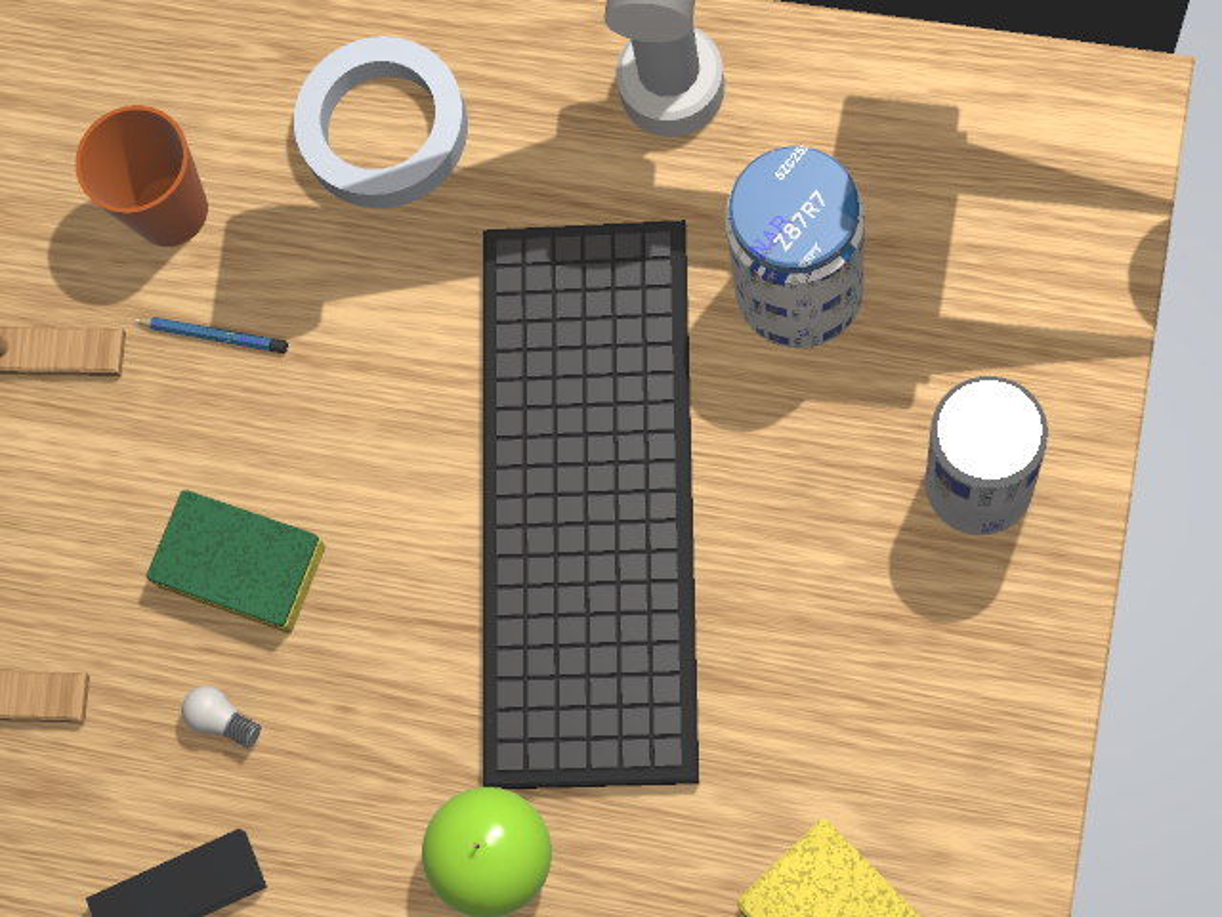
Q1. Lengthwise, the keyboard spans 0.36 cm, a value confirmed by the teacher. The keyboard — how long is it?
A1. Roughly 0.36 metres. The 0.36 cm figure must have the wrong number or unit.

